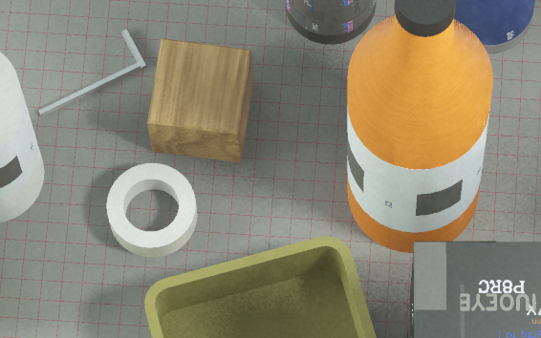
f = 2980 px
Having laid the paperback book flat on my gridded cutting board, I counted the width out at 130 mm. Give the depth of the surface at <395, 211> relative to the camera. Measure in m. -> 1.65 metres
